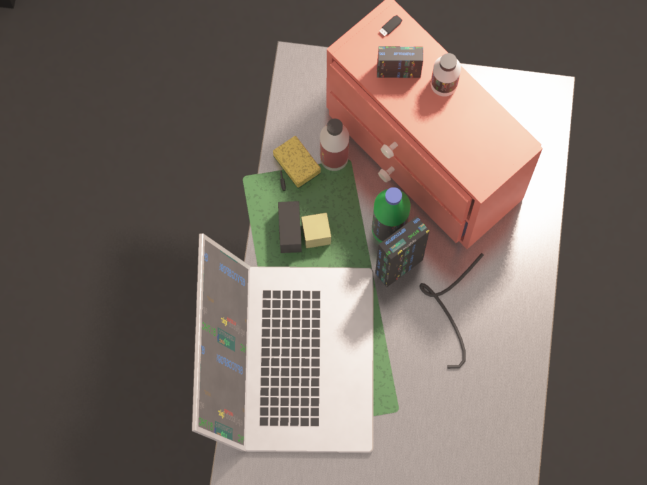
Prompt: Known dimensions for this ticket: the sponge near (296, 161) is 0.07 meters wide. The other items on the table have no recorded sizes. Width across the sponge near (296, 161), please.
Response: 0.07 meters.

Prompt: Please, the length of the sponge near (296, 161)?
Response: About 0.11 meters.

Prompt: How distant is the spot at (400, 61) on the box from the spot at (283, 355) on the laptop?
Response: About 0.7 meters.

